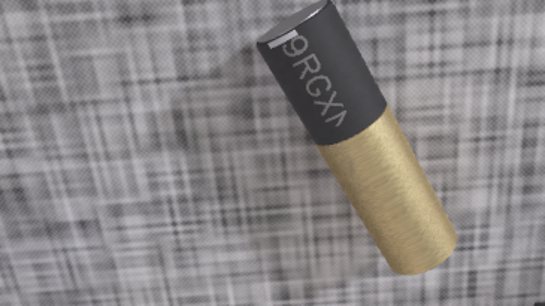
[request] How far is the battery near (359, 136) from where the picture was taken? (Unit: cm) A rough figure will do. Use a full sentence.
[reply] Relative to the camera, the battery near (359, 136) sits at a depth of 9 cm.
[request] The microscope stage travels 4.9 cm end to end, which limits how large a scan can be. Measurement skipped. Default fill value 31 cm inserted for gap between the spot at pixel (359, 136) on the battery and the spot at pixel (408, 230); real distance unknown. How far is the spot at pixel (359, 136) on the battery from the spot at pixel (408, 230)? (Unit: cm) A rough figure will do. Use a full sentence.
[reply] Taking depth into account, the spot at pixel (359, 136) on the battery and the spot at pixel (408, 230) are 2 cm apart.
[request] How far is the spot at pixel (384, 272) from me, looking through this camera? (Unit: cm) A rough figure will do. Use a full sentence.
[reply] Relative to the camera, the spot at pixel (384, 272) sits at a depth of 12 cm.
